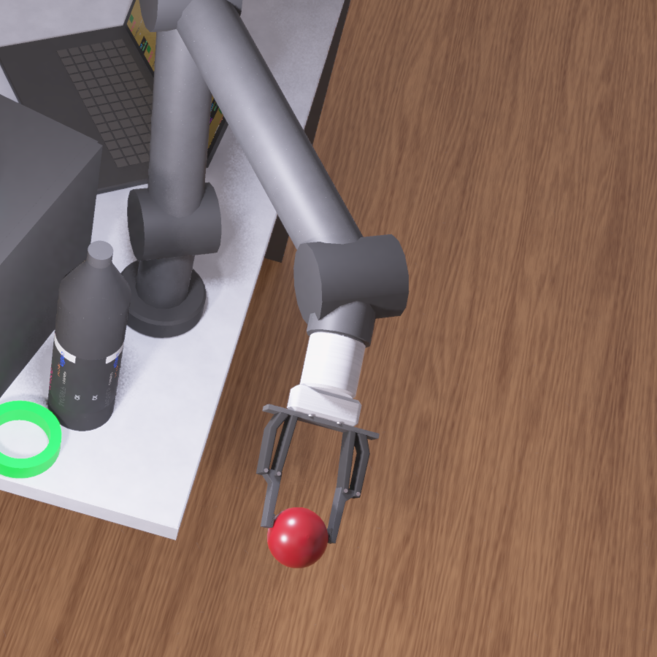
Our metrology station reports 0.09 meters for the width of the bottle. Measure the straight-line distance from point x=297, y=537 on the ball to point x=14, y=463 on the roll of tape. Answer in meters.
Straight line: 0.5 meters.
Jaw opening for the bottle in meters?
Using the given value, 0.09 meters.
